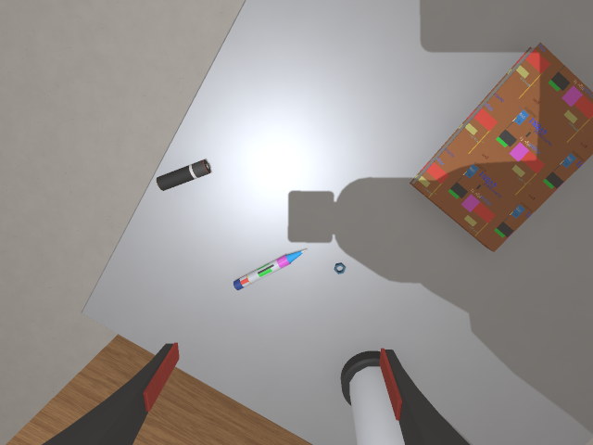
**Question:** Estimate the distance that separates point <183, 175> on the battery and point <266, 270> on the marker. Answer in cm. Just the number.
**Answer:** 15.6

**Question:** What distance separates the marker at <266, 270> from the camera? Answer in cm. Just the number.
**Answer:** 42.9

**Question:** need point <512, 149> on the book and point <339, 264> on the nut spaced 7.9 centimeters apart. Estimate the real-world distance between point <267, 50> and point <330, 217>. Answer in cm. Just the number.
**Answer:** 21.1

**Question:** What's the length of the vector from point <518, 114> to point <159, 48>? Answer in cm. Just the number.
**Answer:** 101.7

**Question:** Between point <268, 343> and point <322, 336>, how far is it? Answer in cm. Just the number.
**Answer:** 7.8

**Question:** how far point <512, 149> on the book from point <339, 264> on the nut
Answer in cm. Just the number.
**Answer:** 24.1

